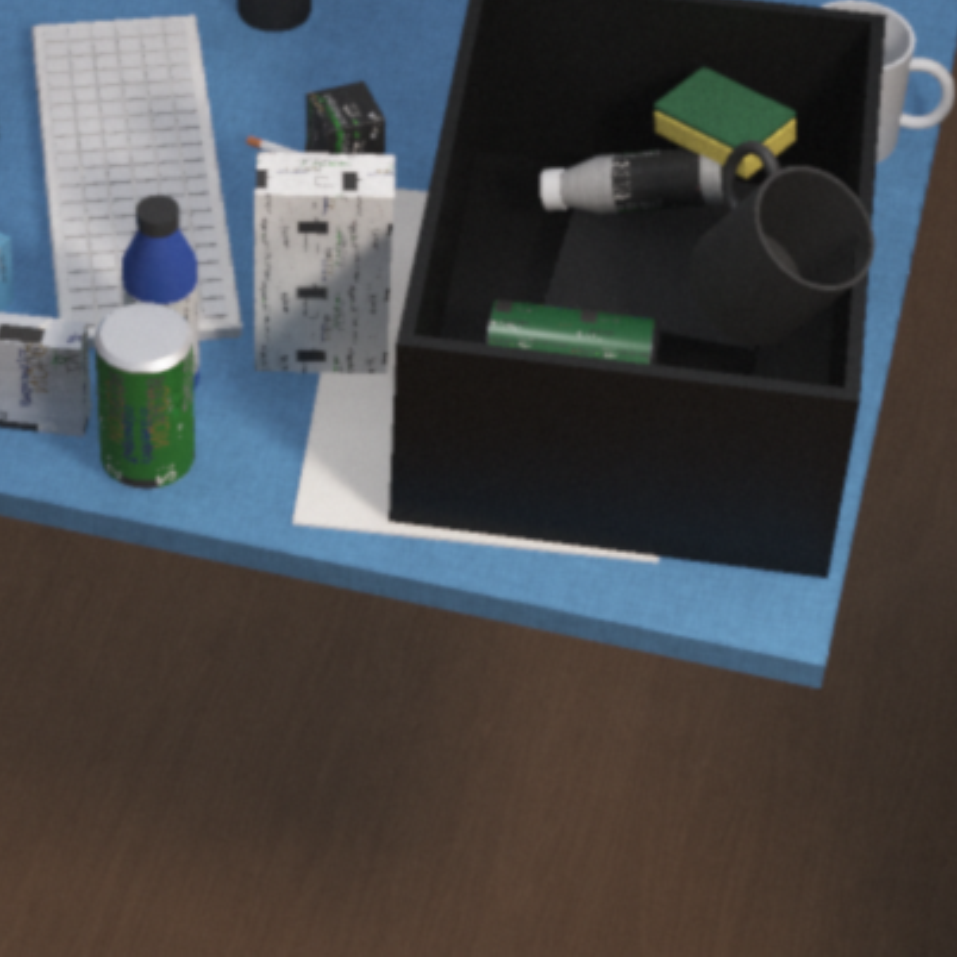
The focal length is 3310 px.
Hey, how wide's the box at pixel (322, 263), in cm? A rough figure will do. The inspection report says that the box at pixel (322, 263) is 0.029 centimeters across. It looks closer to 9 centimeters, so I'd double-check that 0.029 centimeters.
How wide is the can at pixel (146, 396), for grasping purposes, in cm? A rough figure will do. Approx. 6 centimeters
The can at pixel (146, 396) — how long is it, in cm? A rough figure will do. Approx. 13 centimeters
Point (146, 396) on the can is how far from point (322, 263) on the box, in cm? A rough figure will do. Approx. 17 centimeters
